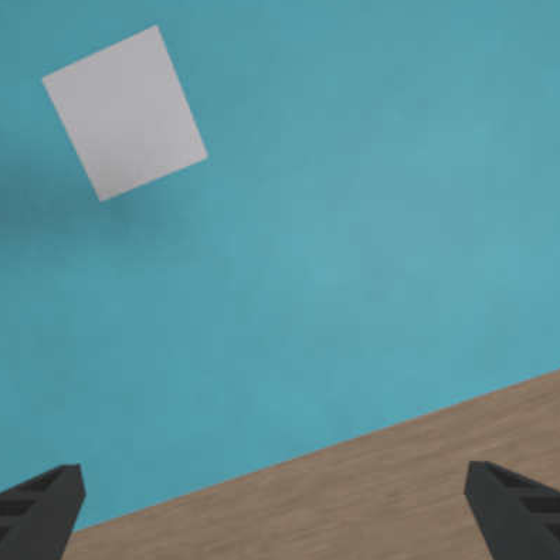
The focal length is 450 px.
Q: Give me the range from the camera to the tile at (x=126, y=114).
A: 279 millimeters
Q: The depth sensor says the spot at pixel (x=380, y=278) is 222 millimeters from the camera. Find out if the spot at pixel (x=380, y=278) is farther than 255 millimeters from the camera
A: no
